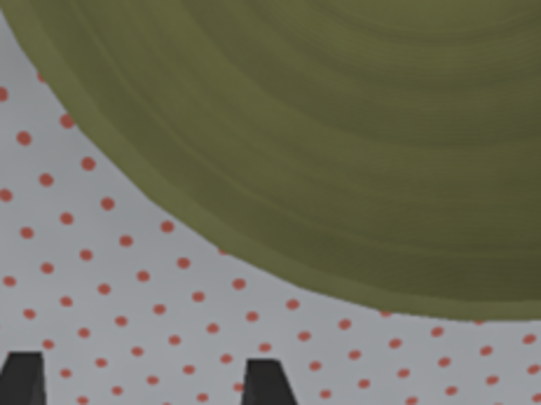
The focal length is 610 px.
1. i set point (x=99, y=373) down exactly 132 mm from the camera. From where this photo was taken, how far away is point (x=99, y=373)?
132 mm
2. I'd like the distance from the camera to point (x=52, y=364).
129 mm
